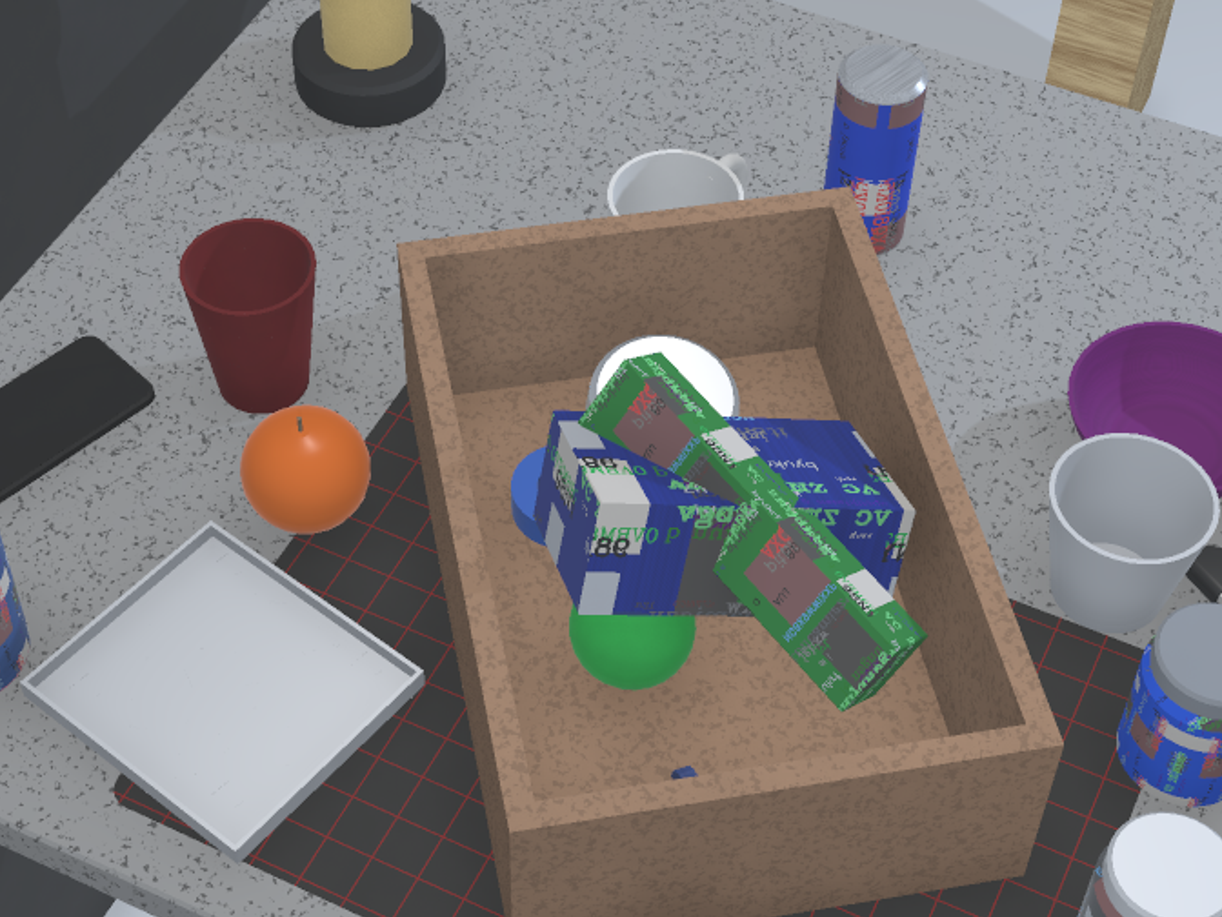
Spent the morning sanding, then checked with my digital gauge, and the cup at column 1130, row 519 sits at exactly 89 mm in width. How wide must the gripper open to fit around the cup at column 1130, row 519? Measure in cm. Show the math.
Real size ≈ 8.9 cm, as given
Answer: 8.9 cm
